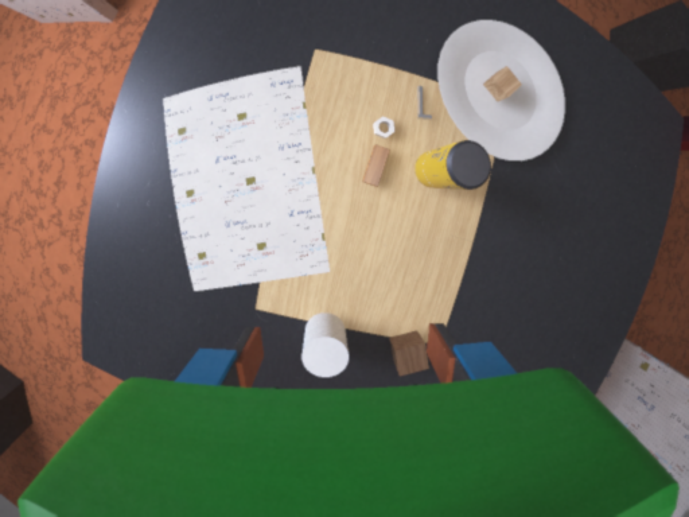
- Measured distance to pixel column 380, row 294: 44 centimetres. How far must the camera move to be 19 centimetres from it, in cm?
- 25 centimetres
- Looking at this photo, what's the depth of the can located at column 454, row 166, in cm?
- approx. 29 centimetres
